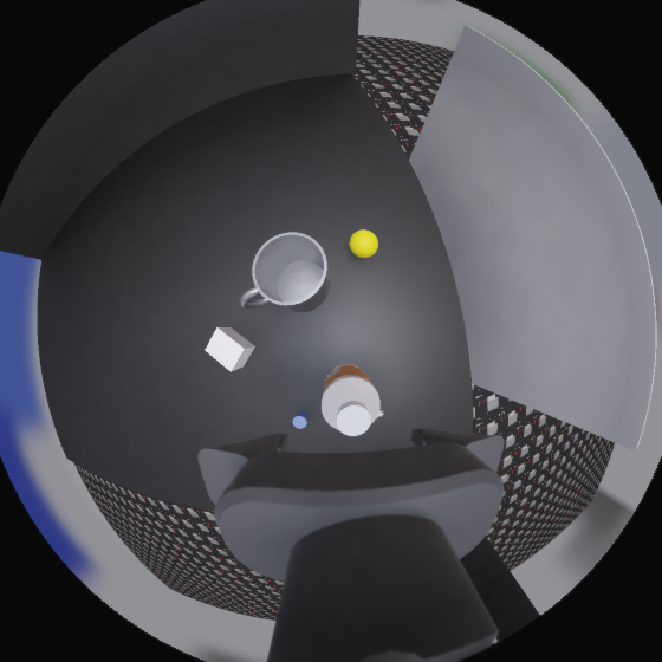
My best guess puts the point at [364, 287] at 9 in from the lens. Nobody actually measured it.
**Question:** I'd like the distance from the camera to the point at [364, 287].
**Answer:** Roughly 12.1 in

